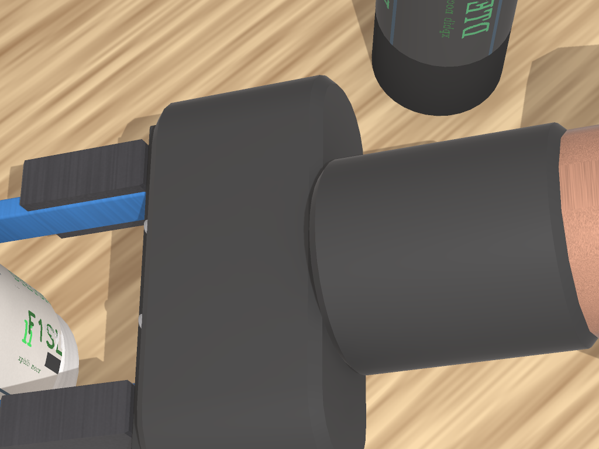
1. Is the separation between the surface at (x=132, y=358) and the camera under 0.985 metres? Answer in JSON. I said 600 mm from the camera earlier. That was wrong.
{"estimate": true}
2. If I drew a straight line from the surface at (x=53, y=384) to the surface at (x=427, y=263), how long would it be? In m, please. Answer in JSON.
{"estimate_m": 0.179}
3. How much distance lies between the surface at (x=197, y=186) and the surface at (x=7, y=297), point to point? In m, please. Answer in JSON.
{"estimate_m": 0.089}
